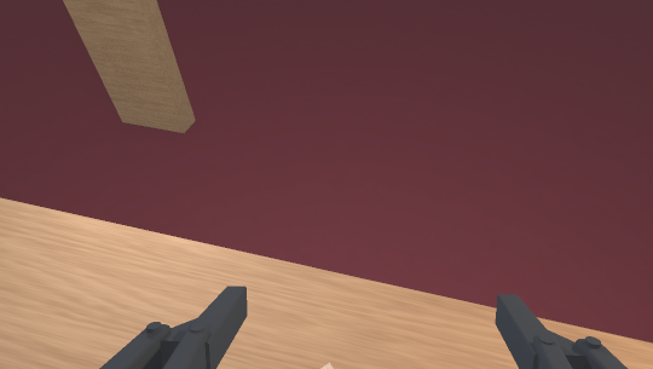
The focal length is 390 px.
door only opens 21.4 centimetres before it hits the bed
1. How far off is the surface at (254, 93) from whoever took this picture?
Looks like 249.3 centimetres.
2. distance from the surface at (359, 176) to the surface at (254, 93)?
That's roughly 98 centimetres.
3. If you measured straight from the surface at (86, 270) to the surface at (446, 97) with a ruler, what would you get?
I get 223.9 centimetres.
